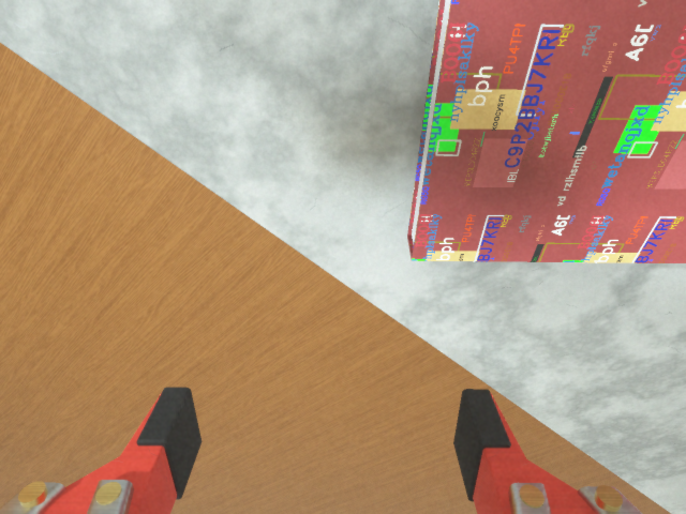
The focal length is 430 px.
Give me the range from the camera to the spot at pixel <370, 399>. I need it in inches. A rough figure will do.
71
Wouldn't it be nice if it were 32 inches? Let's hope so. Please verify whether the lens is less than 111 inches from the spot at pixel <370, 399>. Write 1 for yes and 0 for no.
1
